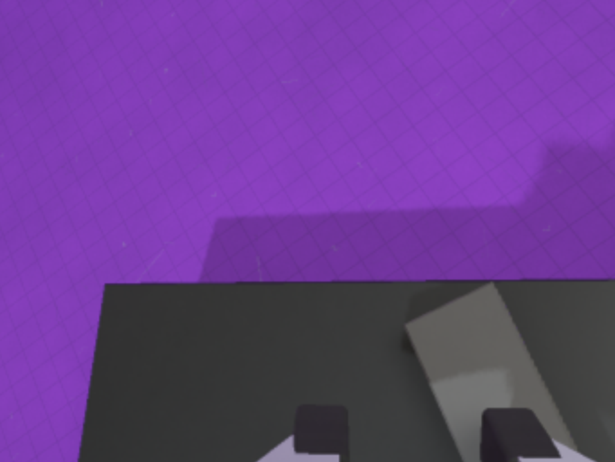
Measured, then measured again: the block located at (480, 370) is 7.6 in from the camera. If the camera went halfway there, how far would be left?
3.8 in
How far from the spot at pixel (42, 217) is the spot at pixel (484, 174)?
8.4 in
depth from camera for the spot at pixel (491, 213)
11.1 in
